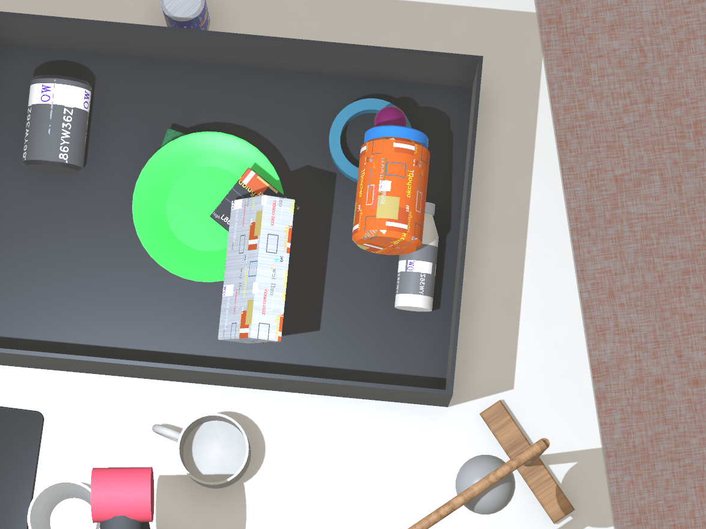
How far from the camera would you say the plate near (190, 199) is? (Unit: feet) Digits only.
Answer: 11.4
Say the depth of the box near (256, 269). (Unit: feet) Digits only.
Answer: 10.9
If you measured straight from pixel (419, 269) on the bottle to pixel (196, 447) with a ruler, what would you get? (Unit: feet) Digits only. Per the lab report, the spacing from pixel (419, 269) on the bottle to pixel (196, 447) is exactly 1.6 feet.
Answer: 1.6
